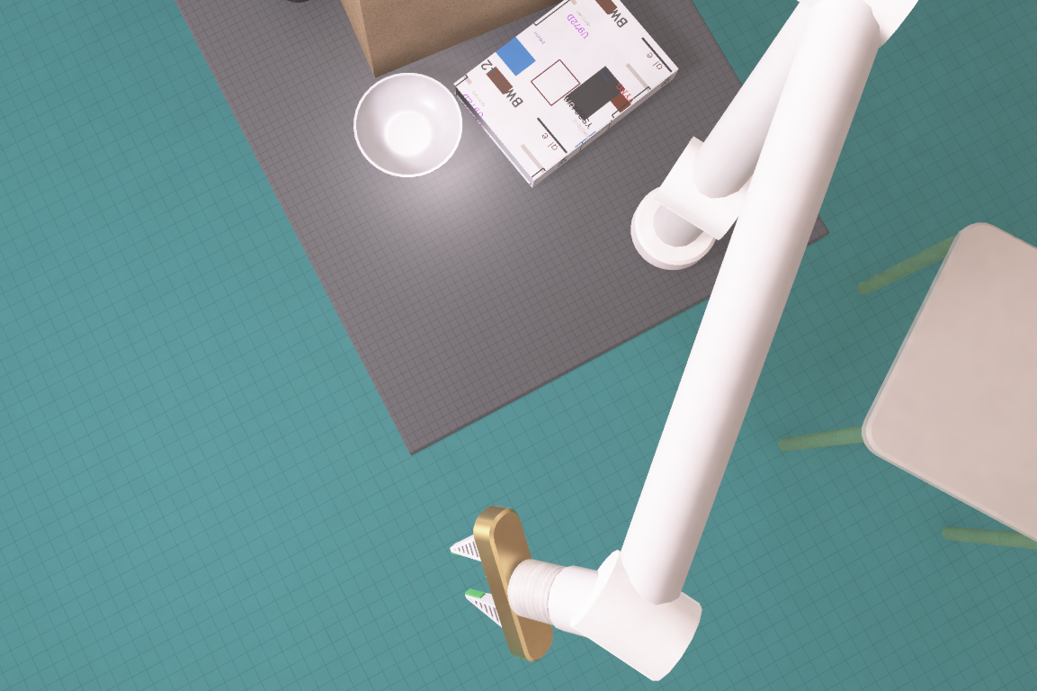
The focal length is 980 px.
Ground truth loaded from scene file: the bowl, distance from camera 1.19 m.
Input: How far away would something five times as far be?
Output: 5.95 m.
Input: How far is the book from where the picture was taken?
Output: 1.172 m.
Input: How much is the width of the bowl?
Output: 0.128 m.
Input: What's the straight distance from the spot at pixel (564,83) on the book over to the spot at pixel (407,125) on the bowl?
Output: 0.194 m.
